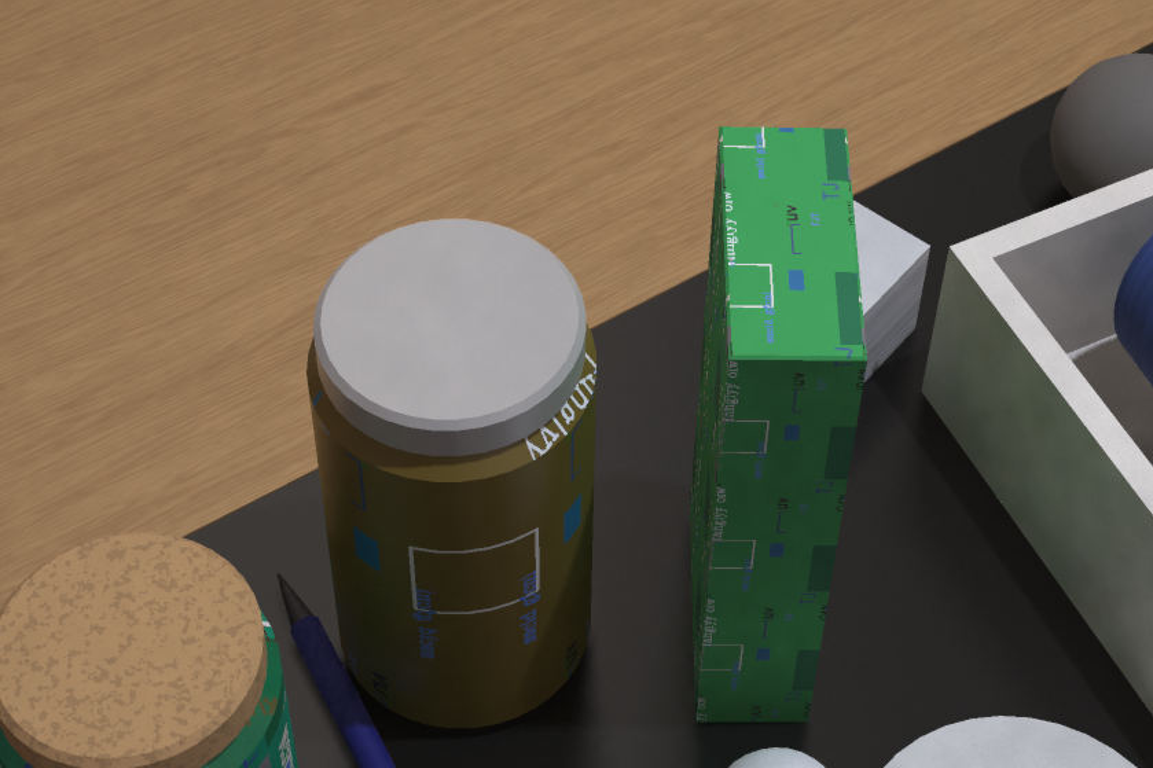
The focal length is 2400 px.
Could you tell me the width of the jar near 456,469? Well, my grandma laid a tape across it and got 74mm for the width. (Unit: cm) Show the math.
Real size = 7.4 cm (as stated)
So the width is 7.4 cm.
